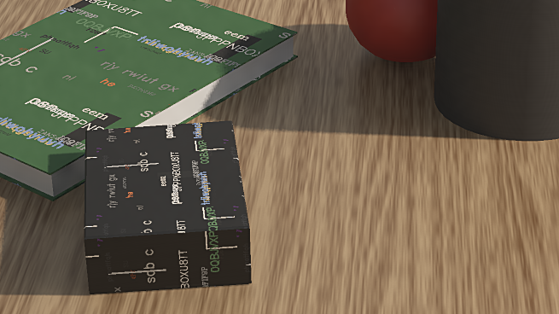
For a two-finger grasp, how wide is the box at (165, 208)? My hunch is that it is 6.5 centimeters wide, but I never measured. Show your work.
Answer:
Depth ≈ 64.2 cm
Edge pixels: (84, 212), (245, 201)
Span in pixels = sqrt((245 - 84)^2 + (212 - 201)^2) = 161 px
Focal length ≈ 1510 px
Real span = depth * span in pixels / focal length = 64.2 * 161 / 1510 = 6.8 cm
